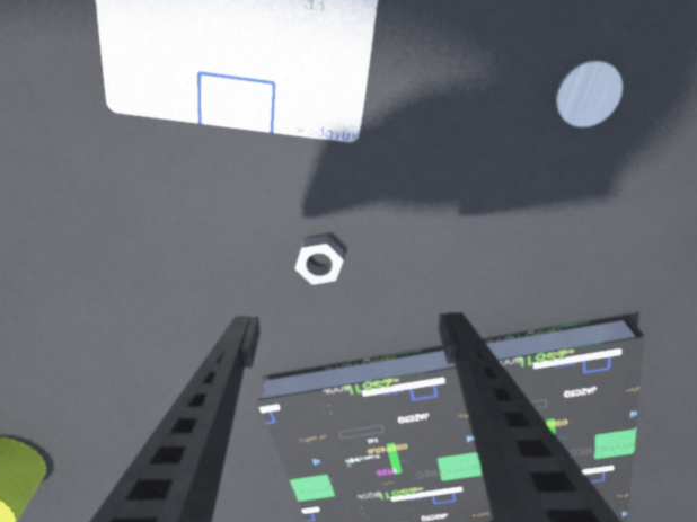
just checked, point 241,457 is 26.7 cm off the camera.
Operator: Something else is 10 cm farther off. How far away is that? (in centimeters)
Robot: 36.7 cm
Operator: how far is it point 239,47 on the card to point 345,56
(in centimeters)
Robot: 3.4 cm
